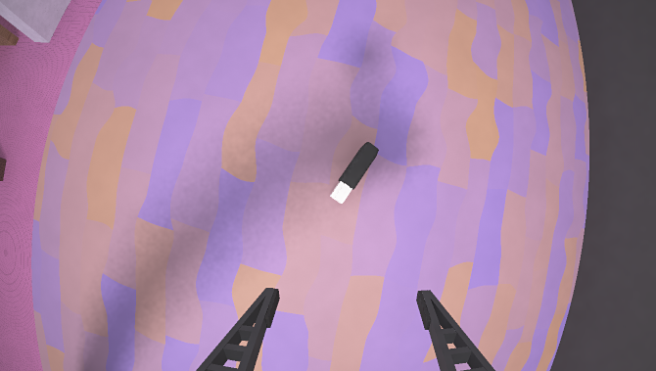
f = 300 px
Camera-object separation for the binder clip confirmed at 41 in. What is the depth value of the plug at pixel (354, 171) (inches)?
9.5 in
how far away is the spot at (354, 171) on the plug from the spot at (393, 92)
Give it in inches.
3.5 in
